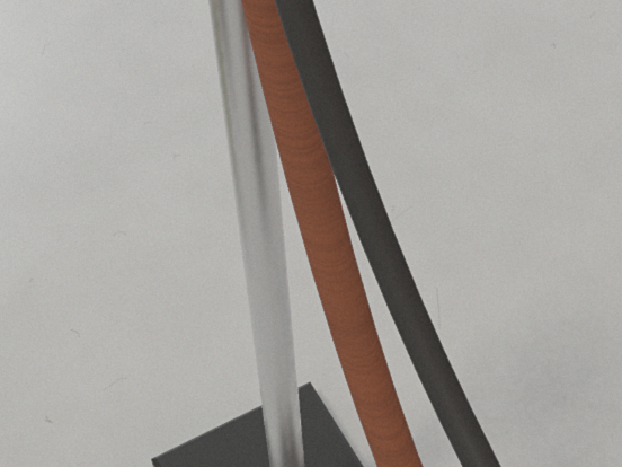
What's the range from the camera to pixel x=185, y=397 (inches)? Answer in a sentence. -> Its depth is about 23.6 in.
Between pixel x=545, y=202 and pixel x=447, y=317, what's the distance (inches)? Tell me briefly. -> 3 in or so.
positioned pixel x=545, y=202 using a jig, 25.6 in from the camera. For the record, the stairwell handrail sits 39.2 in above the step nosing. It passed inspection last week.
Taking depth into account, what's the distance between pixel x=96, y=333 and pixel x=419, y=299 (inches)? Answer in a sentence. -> It comes to 13.3 in.
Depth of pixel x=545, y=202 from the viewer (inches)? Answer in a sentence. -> The camera is 25.6 in from pixel x=545, y=202.
